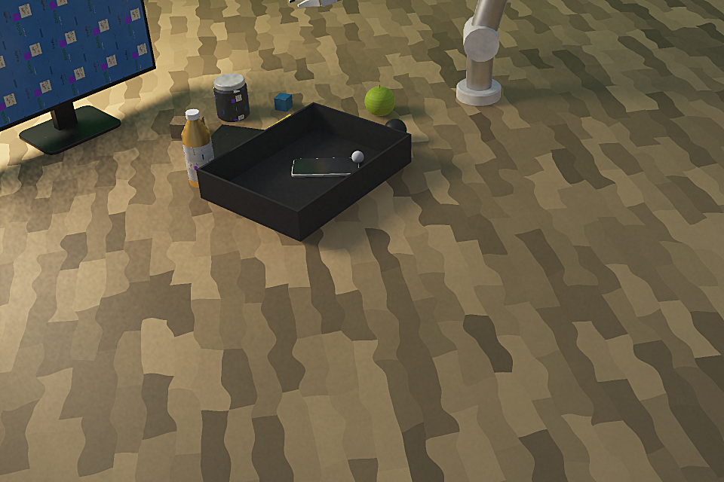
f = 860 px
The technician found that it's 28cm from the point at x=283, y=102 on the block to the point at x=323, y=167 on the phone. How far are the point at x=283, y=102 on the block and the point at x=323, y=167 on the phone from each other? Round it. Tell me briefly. 28cm, as you mentioned.
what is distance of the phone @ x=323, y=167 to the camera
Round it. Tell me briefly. 167cm.
